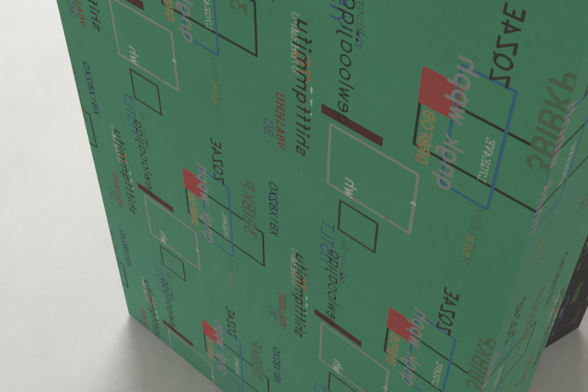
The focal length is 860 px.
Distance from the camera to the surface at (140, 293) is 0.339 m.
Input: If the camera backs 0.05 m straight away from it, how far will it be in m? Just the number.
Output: 0.389
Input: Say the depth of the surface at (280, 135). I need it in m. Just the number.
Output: 0.21
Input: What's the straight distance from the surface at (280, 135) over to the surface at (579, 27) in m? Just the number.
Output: 0.09
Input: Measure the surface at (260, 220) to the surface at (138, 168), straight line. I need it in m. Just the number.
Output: 0.056
